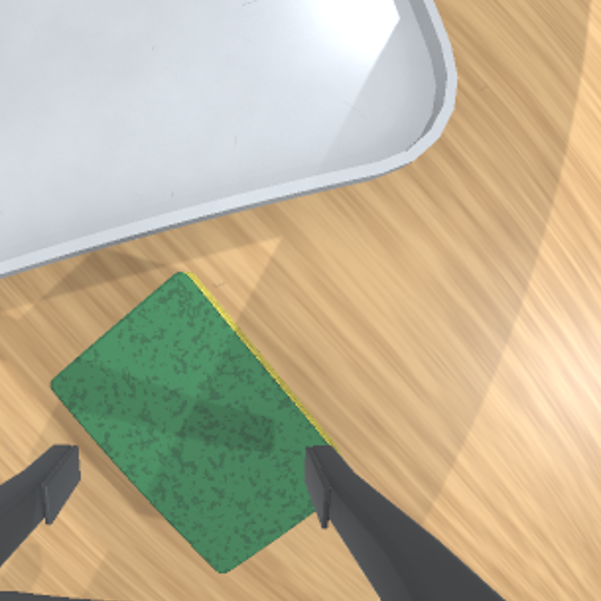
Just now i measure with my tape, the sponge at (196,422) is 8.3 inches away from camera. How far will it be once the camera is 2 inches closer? 6.3 inches
